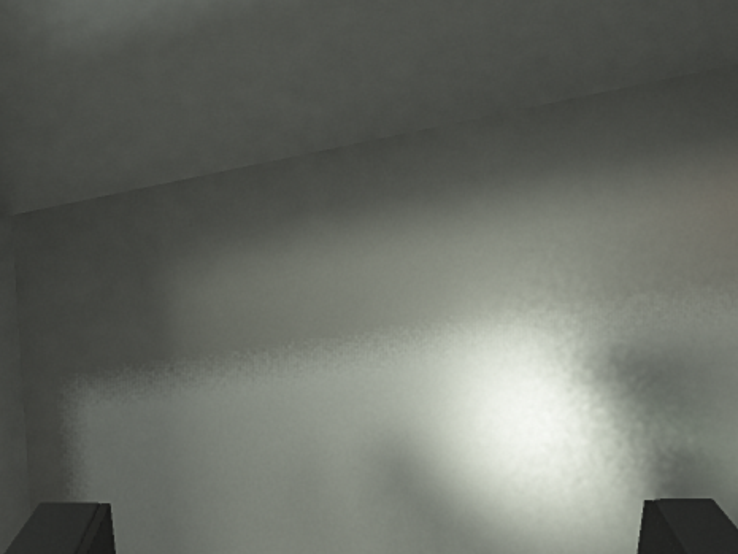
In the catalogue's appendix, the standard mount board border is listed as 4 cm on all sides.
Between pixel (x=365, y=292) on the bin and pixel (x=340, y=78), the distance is 4 cm.
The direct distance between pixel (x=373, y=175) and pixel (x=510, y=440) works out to 5 cm.
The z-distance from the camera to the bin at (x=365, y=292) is 15 cm.
